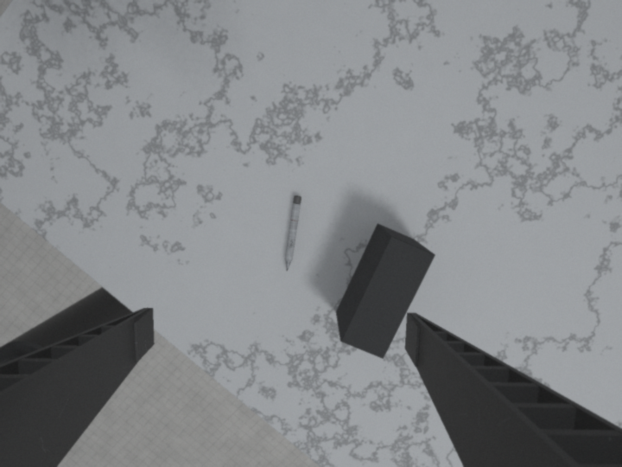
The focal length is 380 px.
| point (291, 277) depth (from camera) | 45 cm. |
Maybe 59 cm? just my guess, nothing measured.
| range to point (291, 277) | 45 cm. |
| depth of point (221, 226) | 44 cm. |
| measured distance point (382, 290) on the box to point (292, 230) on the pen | 12 cm. |
